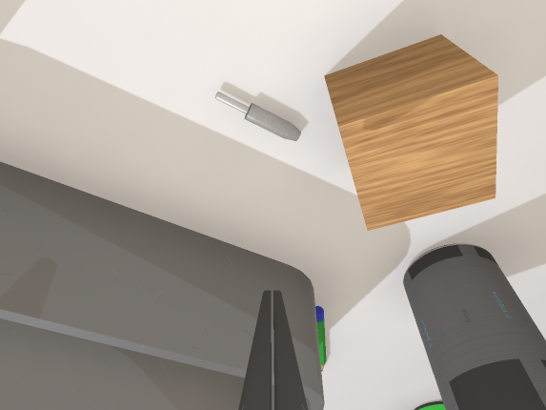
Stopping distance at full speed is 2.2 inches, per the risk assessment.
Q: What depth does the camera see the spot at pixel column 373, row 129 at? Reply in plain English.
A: The distance from the camera to the spot at pixel column 373, row 129 is 5.4 inches.
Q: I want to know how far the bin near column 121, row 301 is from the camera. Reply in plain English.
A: The camera sees the bin near column 121, row 301 at a depth of 7.4 inches.
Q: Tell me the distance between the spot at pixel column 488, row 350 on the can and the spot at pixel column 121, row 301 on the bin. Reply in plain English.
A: From the spot at pixel column 488, row 350 on the can to the spot at pixel column 121, row 301 on the bin it is 7.7 inches.
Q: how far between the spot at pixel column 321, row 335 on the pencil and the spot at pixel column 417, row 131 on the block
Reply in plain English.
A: Taking depth into account, the spot at pixel column 321, row 335 on the pencil and the spot at pixel column 417, row 131 on the block are 8.8 inches apart.
